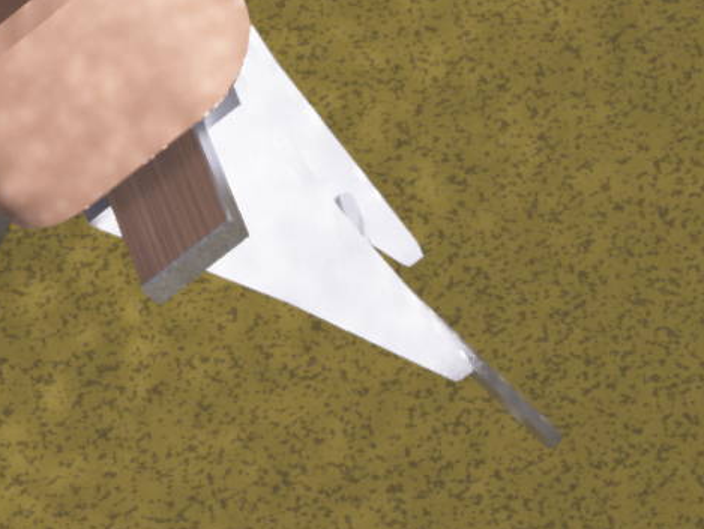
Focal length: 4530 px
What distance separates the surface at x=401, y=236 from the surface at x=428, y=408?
Roughly 13.9 cm.

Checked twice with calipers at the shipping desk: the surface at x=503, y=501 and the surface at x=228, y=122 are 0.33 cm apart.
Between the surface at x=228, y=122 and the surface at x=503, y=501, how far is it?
About 23.4 cm, going by the photo. Is 0.33 cm a typo?

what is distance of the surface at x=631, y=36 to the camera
Roughly 108.3 cm.

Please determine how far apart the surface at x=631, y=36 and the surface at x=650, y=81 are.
Roughly 1.6 cm.

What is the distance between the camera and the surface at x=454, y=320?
Roughly 103.6 cm.

